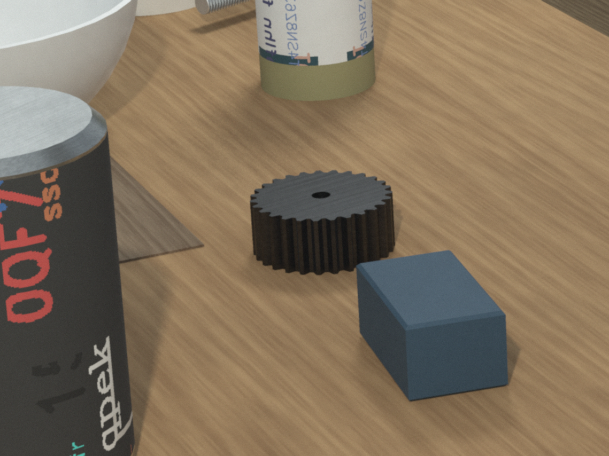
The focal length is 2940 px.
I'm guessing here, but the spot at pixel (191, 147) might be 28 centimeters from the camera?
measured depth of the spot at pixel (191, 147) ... 114 centimeters
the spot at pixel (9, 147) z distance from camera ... 82 centimeters
